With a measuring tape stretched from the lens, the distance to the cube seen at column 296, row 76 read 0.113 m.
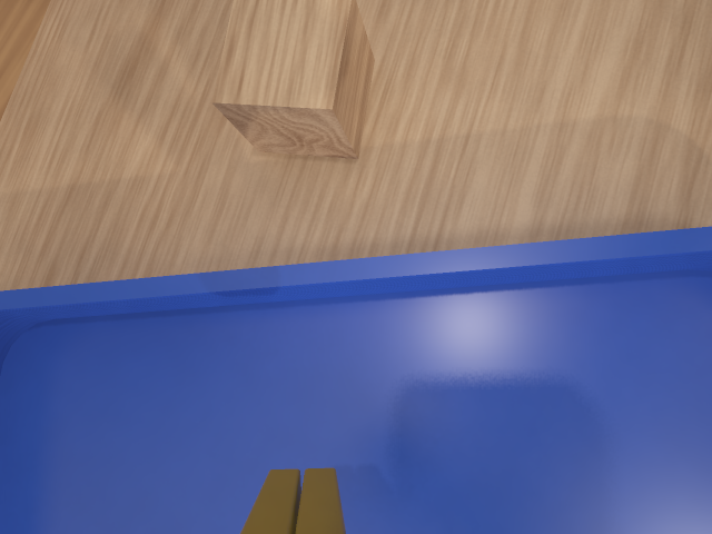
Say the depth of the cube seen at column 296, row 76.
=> 0.113 m.
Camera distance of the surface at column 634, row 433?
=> About 0.109 m.
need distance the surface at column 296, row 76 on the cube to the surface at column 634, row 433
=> About 0.097 m.
